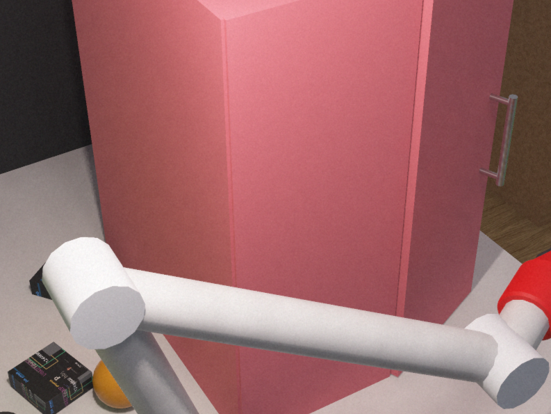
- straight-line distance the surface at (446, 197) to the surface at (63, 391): 56 cm
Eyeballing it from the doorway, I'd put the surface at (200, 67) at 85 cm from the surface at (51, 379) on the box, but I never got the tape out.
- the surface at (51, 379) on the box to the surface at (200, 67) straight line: 55 cm
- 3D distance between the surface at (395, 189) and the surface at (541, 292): 21 cm
